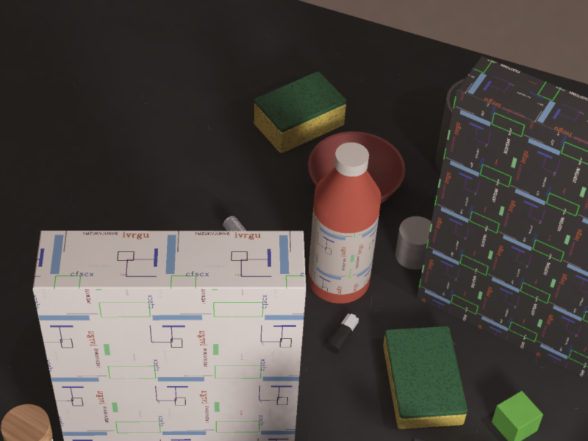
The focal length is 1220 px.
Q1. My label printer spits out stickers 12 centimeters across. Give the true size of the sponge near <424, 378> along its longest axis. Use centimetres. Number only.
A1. 9.8

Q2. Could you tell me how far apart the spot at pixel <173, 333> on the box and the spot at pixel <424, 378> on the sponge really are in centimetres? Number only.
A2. 31.2

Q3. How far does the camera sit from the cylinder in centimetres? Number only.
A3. 121.8

